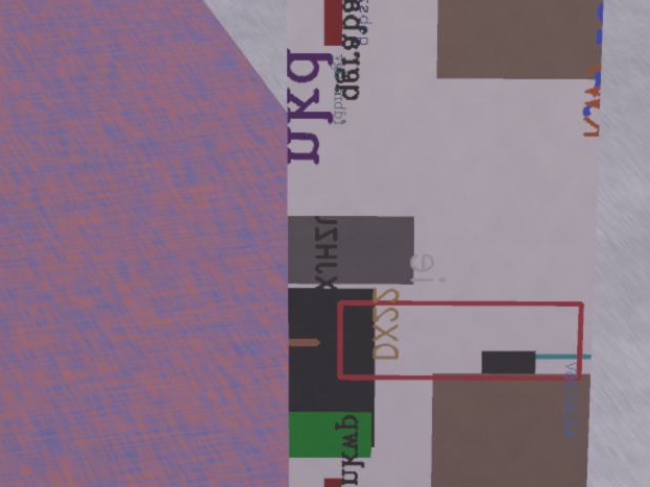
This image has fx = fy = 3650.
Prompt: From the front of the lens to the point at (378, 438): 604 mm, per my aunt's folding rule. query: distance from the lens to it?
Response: 604 mm.

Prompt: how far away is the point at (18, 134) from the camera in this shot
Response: Around 1045 mm.

